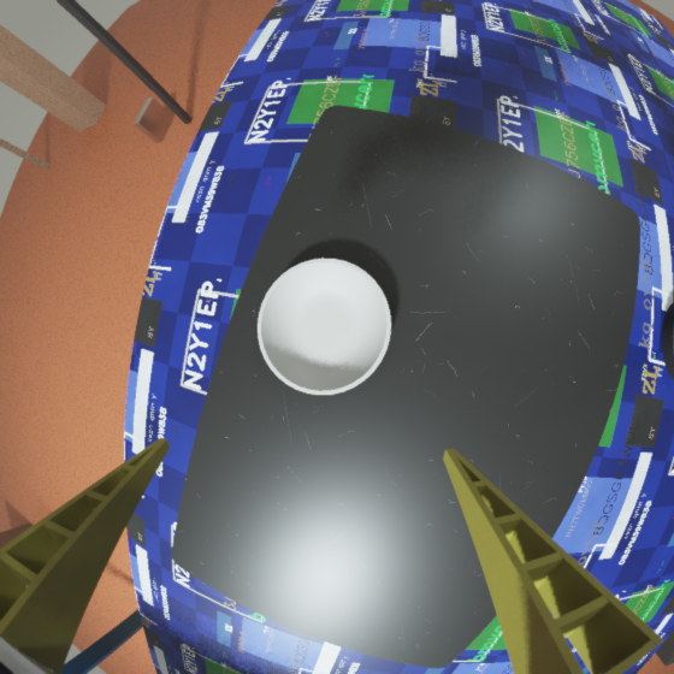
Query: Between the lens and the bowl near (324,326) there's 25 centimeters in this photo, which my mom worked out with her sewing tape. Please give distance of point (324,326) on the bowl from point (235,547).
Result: 24.2 centimeters
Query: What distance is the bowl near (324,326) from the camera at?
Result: No need to estimate: it's 25 centimeters.
